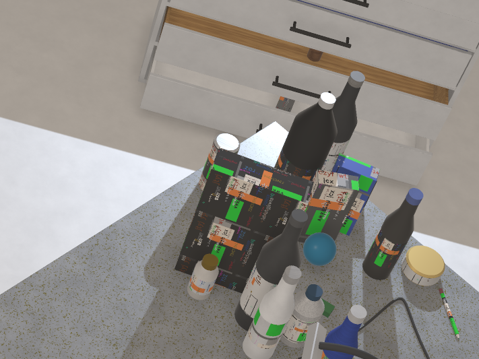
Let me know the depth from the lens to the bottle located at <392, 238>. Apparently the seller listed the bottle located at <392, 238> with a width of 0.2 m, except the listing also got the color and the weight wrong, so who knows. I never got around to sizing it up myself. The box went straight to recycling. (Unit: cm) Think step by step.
Actual size ~ 5.8 cm
Opposite edges: (381, 226), (407, 240)
Size in pixels = sqrt((407 - 381)**2 + (240 - 226)**2) = 30 px
Focal length ~ 1450 px
Depth = focal length * actual size / size in pixels = 1450 * 5.8 / 30 = 280.3 cm
